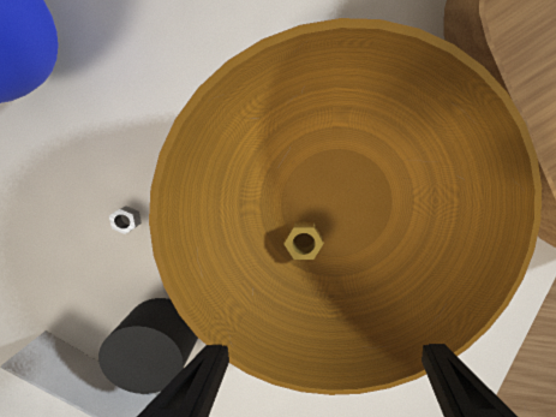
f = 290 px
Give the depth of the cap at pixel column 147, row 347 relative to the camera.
17.3 centimeters from the camera.

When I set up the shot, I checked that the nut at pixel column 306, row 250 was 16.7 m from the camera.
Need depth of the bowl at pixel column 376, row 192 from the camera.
Looks like 16 centimeters.

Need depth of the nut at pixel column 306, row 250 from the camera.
Roughly 16.7 centimeters. The 16.7 m figure must have the wrong number or unit.

